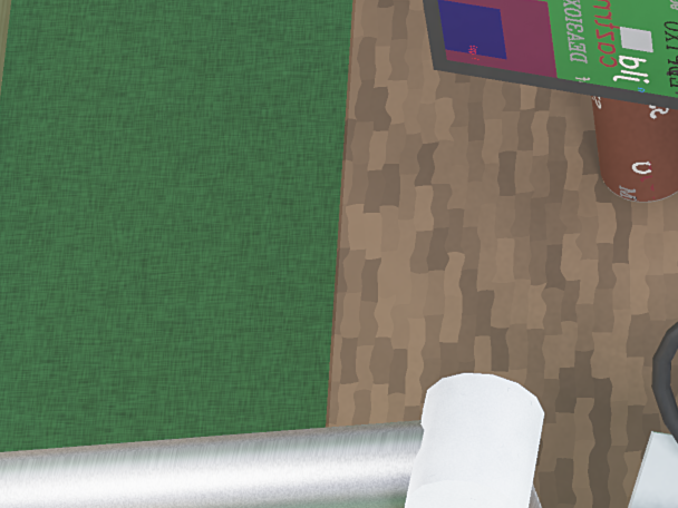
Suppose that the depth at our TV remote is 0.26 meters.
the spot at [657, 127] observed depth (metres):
2.83
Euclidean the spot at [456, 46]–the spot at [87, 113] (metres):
1.06
